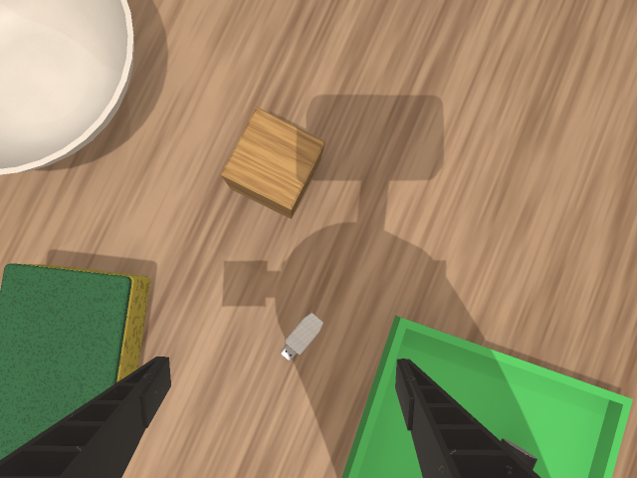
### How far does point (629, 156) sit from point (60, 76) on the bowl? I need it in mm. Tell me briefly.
I'd say 374 millimetres.

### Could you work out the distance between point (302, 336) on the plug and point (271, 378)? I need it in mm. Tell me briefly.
~33 millimetres

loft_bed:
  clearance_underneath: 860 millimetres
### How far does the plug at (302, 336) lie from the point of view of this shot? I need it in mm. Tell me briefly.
The plug at (302, 336) sits about 268 millimetres away.

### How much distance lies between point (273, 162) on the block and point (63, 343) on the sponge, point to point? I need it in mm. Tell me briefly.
That's roughly 144 millimetres.

